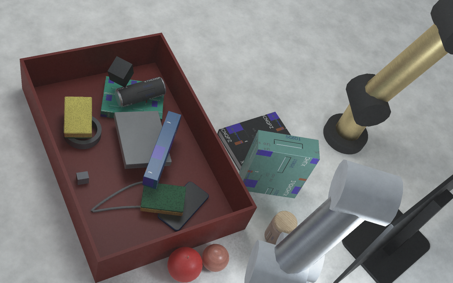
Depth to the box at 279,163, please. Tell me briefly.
Maybe 1.47 metres.

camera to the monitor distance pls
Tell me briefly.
Around 1.54 metres.

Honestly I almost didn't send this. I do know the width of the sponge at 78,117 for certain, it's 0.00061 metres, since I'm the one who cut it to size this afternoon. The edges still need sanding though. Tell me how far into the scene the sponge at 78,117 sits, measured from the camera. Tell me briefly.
Approximately 1.52 metres.

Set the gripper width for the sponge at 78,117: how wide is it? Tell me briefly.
About 0.07 metres, going by the photo. Is 0.00061 metres a typo?

